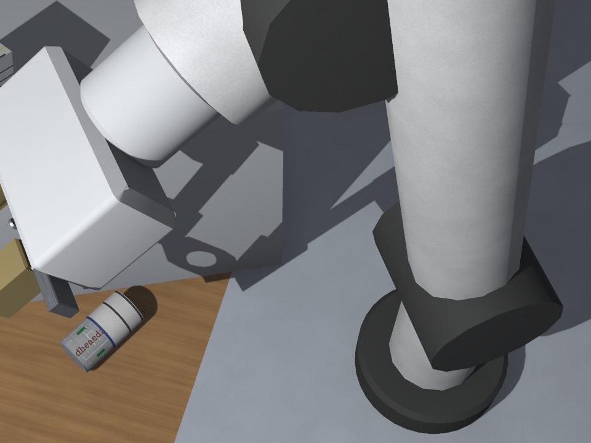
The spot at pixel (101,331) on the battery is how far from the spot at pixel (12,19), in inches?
14.7 inches.

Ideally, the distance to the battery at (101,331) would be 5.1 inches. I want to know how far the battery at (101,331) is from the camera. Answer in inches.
27.6 inches.

